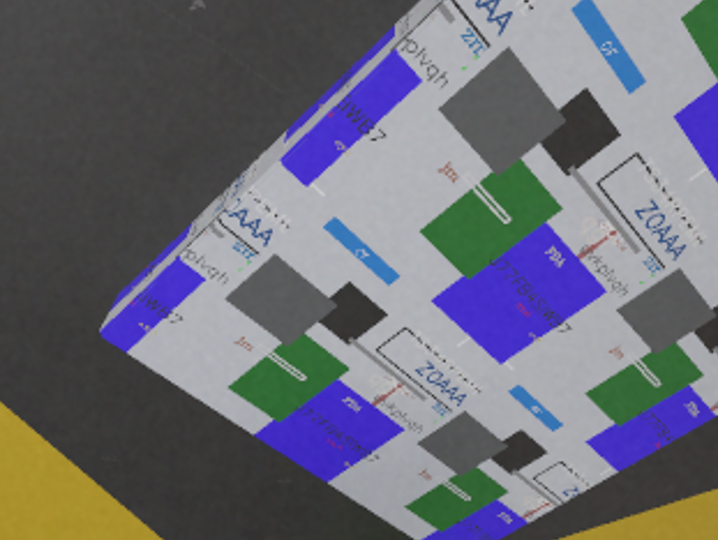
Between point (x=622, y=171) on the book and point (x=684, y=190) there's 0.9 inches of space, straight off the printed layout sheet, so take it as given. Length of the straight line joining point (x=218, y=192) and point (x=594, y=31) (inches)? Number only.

5.4

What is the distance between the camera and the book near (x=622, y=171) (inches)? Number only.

9.1

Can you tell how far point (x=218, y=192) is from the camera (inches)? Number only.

10.6

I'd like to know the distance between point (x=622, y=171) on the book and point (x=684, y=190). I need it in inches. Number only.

0.9

